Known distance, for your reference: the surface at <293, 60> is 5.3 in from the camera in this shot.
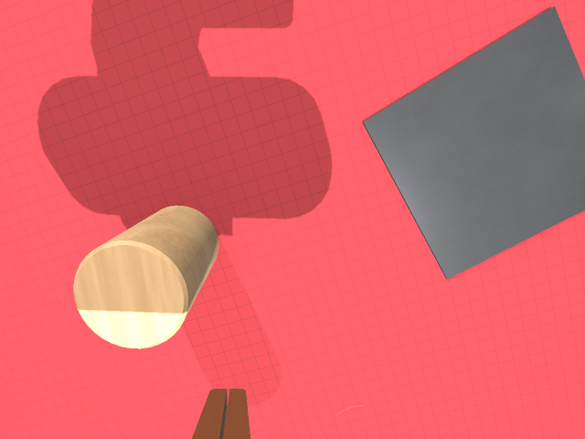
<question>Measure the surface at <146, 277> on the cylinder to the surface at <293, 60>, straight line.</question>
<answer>About 3.8 in</answer>
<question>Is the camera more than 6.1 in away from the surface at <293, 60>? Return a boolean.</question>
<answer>False</answer>
